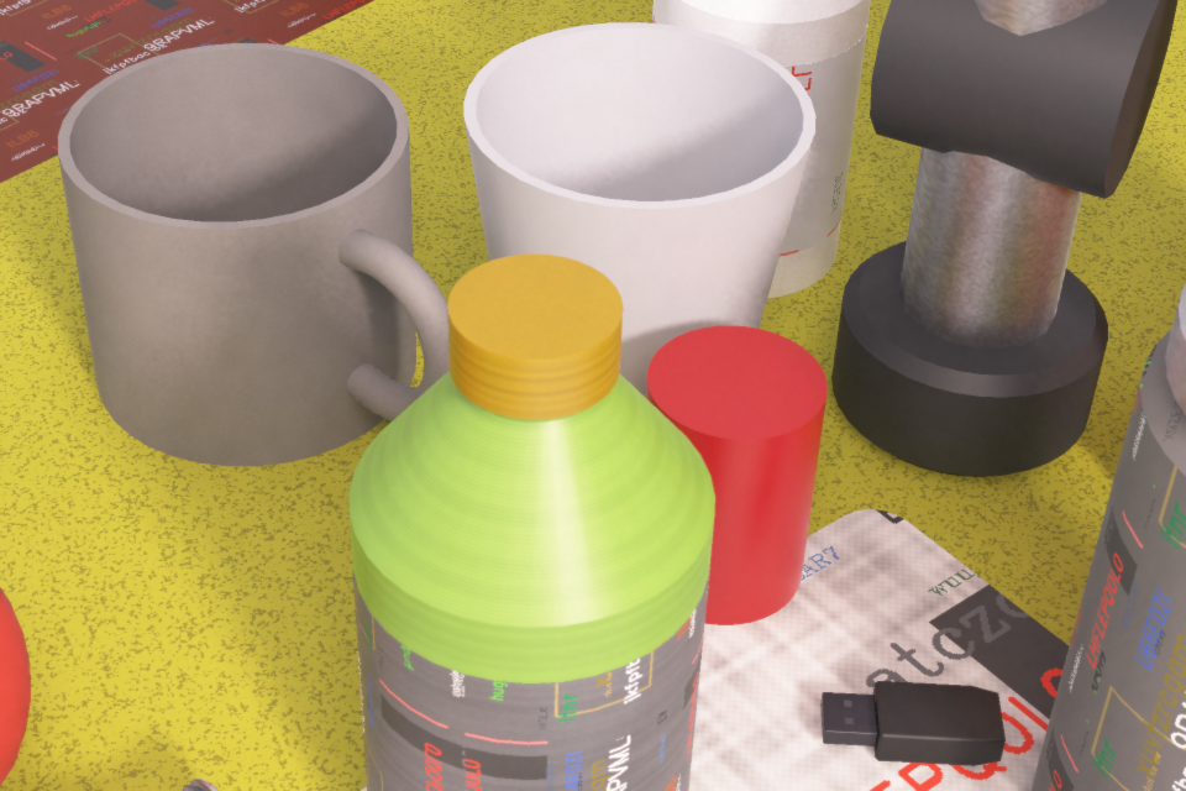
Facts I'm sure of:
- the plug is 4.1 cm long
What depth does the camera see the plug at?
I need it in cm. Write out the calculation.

True size = 4.1 cm (given)
Endpoints: (822, 717), (1003, 727)
Size in the image = √((1003 - 822)² + (727 - 717)²) = 181 px
Focal length ≈ 1980 px
Depth = focal length · true size / size in the image = 1980 · 4.1 / 181 = 44.9 cm
